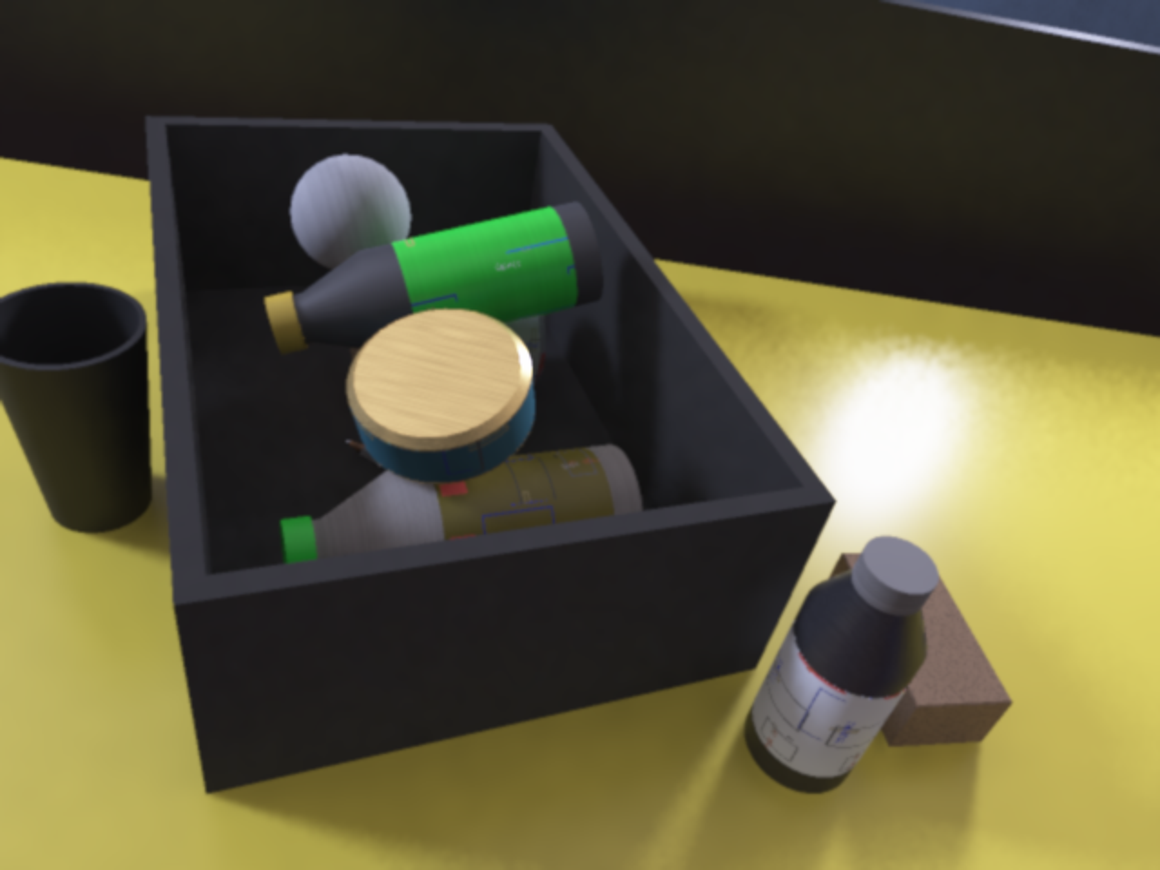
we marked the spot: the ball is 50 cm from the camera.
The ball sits 50 cm from the camera.
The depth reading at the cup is 40.2 cm.
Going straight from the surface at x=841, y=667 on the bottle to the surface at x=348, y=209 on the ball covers 34 cm.
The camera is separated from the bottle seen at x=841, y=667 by 36.5 cm.
